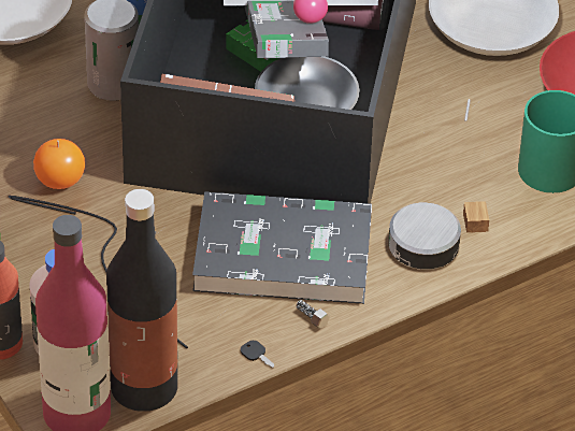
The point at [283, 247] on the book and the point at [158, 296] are 1 foot apart.
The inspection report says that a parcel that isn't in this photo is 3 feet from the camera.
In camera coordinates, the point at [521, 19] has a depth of 11 feet.
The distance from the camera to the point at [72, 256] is 9 feet.
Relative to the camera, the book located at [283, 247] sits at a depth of 10 feet.
